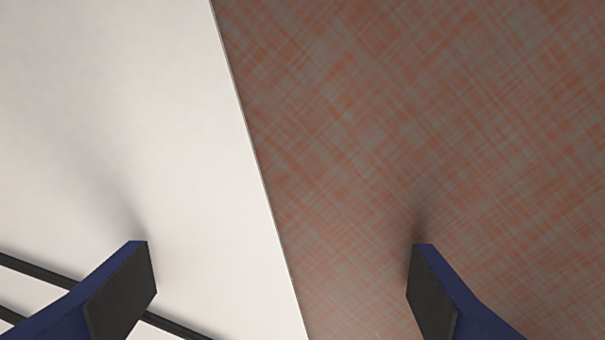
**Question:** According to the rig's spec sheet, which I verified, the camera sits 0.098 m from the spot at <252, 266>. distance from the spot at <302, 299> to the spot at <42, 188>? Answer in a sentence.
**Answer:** The vector from the spot at <302, 299> to the spot at <42, 188> has a length of 0.091 m.

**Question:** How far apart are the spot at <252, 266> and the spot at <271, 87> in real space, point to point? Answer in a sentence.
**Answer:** The 3D distance between the spot at <252, 266> and the spot at <271, 87> comes to 0.058 m.

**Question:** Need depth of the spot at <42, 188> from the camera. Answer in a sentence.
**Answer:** The range from the camera to the spot at <42, 188> is 0.092 m.

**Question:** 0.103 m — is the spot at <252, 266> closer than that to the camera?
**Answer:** Yes.

